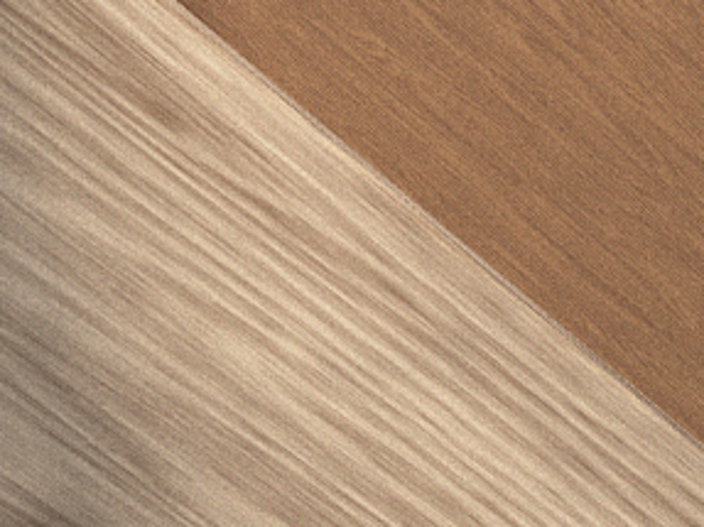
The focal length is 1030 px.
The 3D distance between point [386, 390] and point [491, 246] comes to 100.5 centimetres.
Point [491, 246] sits 126.6 centimetres from the camera.
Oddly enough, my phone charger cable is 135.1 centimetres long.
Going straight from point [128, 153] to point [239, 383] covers 6.7 centimetres.
